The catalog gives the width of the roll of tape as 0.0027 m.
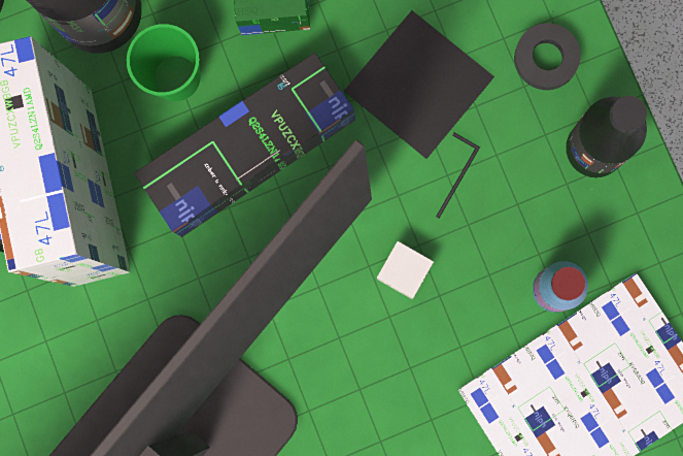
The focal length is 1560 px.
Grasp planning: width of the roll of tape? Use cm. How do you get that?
0.0027 m can't be right, so I'll go by the picture.
Distance ≈ 157.5 cm
Edges: (514, 56), (580, 56)
Size in the image = 580 - 514 = 66 px
True size = distance × size in the image / focal length = 157.5 × 66 / 1560 = 6.7 cm
